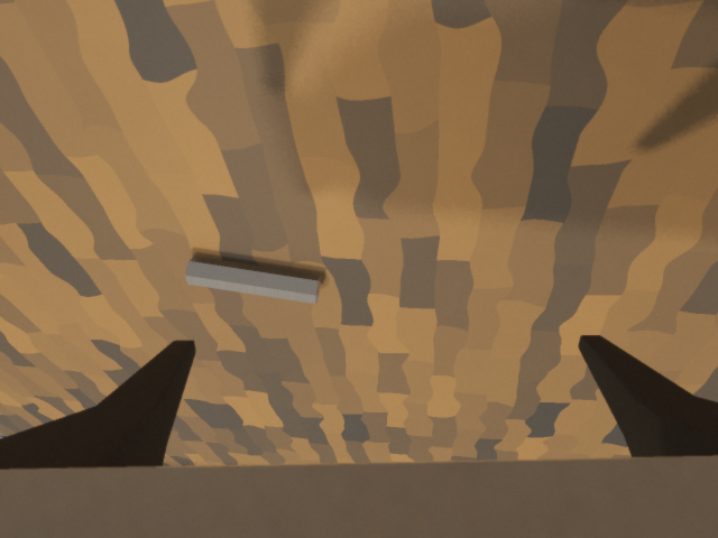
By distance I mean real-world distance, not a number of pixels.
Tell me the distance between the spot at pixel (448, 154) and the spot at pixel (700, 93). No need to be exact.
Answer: ~2 inches.
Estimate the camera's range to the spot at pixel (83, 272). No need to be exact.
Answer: ~8 inches.
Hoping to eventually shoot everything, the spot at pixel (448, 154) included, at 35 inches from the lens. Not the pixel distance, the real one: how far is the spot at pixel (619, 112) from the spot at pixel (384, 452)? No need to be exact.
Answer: ~9 inches.
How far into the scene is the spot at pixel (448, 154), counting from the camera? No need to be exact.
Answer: ~5 inches.
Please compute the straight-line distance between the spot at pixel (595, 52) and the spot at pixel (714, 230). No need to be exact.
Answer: ~3 inches.
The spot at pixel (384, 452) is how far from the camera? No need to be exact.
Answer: ~12 inches.
